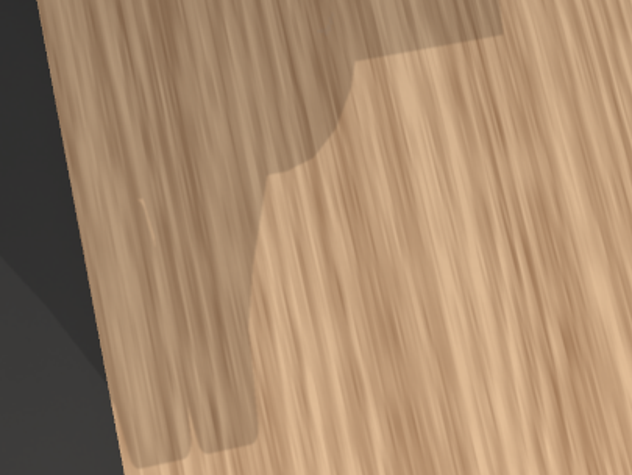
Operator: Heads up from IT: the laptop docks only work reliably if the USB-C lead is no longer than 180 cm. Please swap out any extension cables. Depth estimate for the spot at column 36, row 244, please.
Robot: 17 cm
